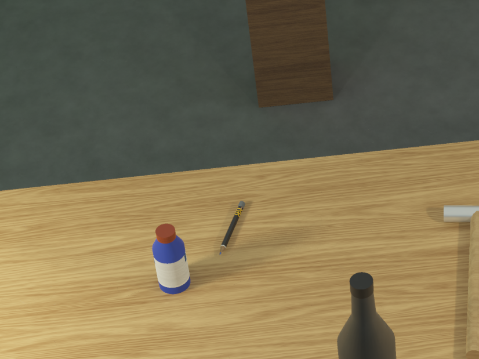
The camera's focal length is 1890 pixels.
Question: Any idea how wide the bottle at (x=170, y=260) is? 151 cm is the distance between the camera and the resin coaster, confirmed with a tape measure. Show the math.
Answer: Depth ≈ 288.8 cm
Edge pixels: (154, 261), (185, 256)
Size in the image = √((185 - 154)² + (261 - 256)²) = 31 px
Real size = depth · size in the image / focal length = 288.8 · 31 / 1890 = 4.7 cm
